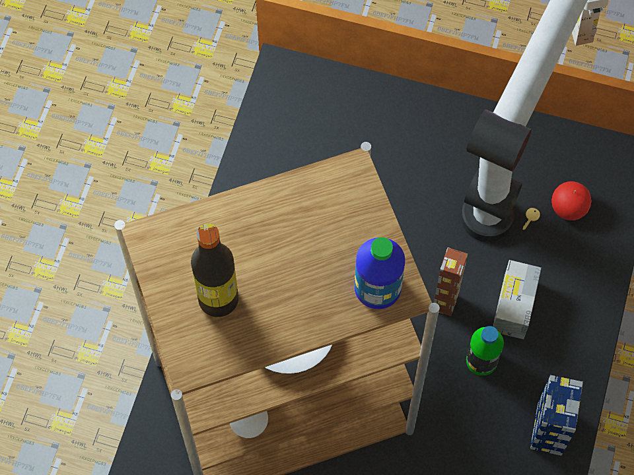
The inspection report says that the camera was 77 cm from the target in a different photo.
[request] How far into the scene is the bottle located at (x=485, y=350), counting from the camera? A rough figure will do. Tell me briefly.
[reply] I'd say 267 cm.
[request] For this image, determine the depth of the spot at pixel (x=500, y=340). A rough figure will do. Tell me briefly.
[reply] Maybe 268 cm.
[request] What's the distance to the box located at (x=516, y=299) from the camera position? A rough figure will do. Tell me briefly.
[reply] About 276 cm.
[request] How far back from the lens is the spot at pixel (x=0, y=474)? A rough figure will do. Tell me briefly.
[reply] Close to 341 cm.
